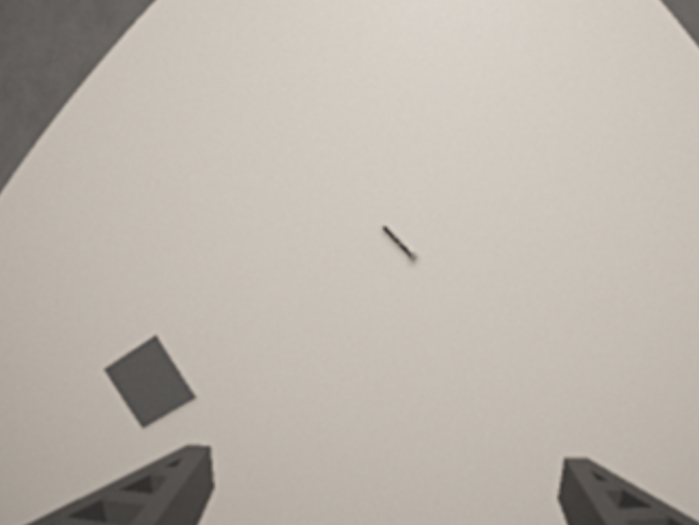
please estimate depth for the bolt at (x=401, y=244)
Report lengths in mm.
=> 380 mm from the camera.
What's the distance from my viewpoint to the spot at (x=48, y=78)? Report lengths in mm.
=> It's 1160 mm away.
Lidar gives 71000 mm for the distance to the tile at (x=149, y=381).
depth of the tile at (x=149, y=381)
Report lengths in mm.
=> I think there's been a mix-up: it looks like 416 mm, not 71000 mm.
